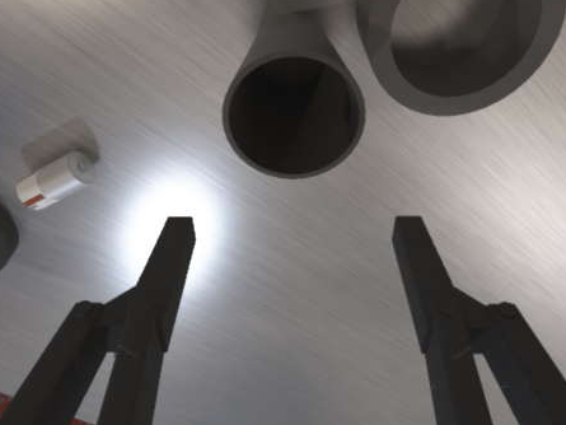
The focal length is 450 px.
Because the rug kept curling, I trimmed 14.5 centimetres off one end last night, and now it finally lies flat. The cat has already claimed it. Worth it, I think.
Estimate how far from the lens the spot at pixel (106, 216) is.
It's roughly 37.4 centimetres from the lens.
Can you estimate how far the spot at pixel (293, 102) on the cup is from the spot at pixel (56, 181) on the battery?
Around 17.6 centimetres, point to point.
